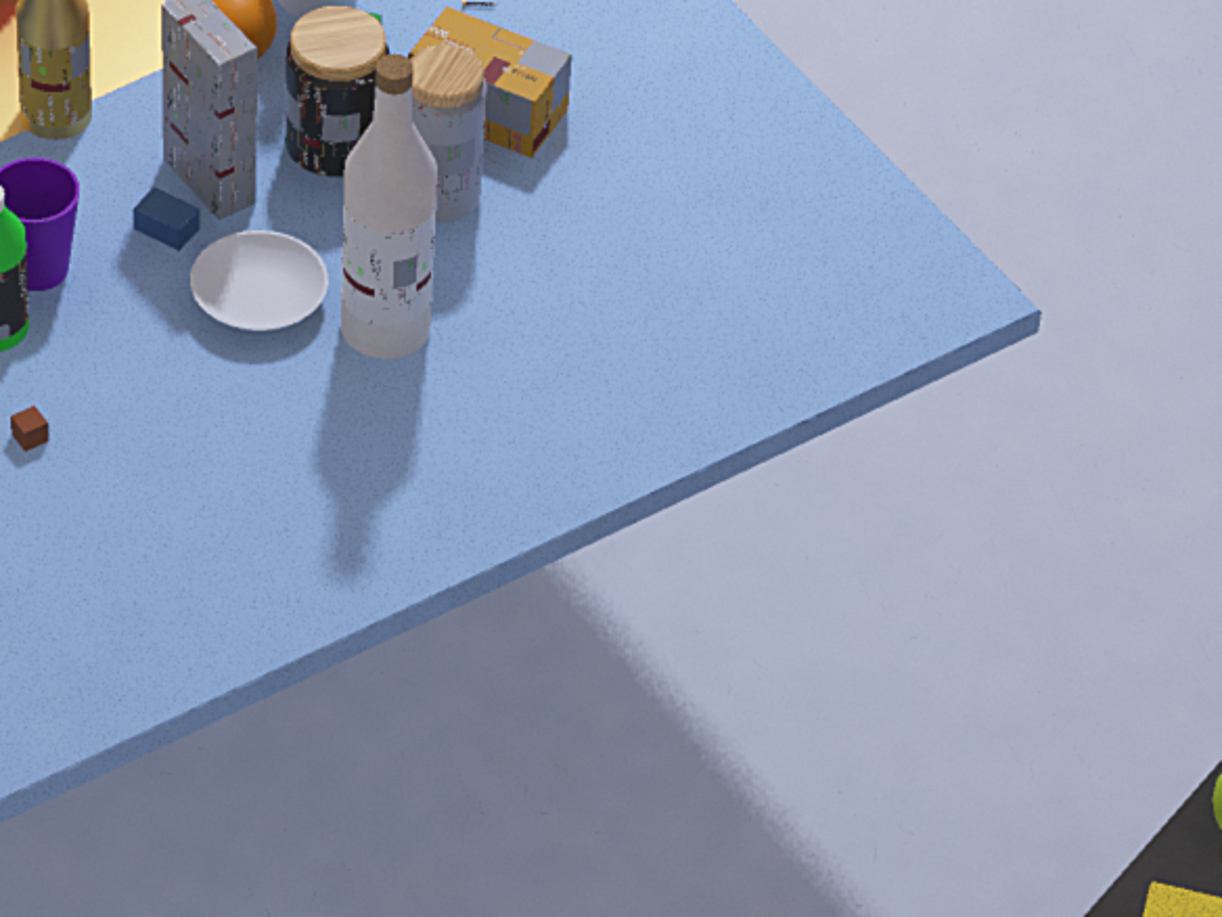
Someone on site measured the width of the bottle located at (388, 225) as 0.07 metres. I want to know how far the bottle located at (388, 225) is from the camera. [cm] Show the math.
True size ≈ 7.0 cm (as stated)
Opposite edges: (343, 205), (433, 207)
Size in pixels = √((433 − 343)² + (207 − 205)²) = 90 px
Focal length ≈ 4980 px
Depth = focal length × true size / size in pixels = 4980 × 7.0 / 90 = 387.3 cm
